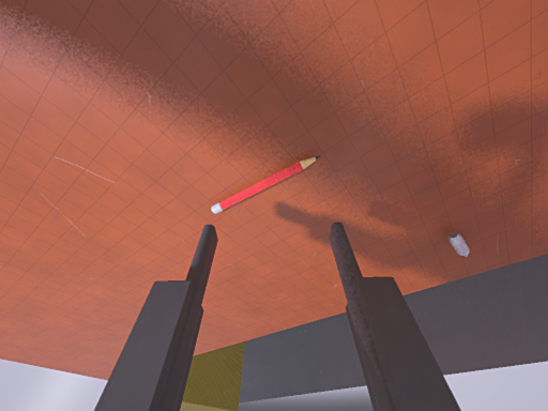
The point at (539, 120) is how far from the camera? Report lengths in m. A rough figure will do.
0.16
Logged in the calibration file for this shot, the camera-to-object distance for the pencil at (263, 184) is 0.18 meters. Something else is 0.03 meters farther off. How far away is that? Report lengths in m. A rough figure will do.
0.21
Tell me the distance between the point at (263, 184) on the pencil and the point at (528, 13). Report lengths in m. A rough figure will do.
0.18
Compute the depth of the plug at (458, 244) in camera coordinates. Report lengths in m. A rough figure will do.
0.22
